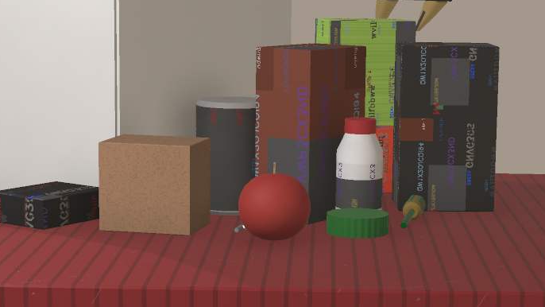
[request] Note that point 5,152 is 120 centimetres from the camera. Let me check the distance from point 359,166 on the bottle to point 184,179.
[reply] 13.7 centimetres
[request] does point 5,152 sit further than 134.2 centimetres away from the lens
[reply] no
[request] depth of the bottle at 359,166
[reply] 109.5 centimetres
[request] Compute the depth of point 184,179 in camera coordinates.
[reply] 105.1 centimetres
